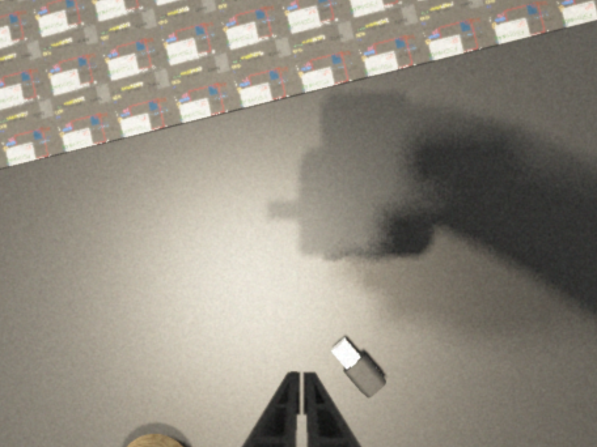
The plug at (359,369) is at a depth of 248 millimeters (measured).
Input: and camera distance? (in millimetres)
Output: 248
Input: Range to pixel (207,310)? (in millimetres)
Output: 266
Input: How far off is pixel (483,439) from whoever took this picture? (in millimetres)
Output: 254
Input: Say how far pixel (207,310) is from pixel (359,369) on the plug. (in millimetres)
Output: 111
